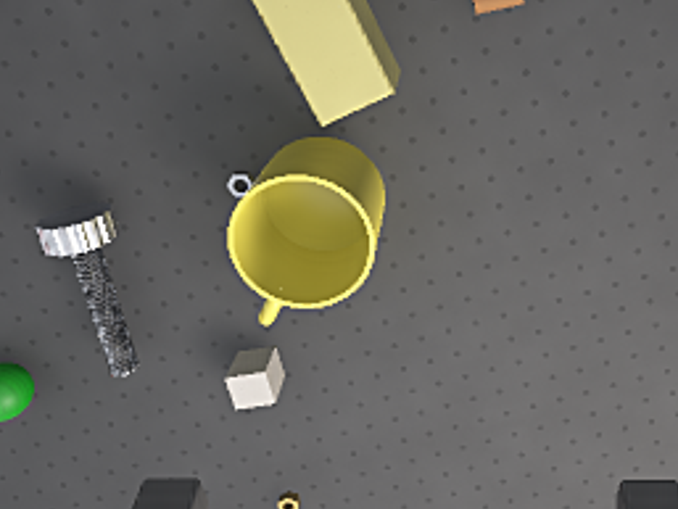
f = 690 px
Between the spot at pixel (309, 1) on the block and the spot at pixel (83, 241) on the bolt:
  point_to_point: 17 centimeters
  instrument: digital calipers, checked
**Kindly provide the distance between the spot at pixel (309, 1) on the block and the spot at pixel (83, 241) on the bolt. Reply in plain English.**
The answer is 17 centimeters.

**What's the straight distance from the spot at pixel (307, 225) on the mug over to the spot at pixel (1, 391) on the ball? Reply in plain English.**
I get 19.1 centimeters.

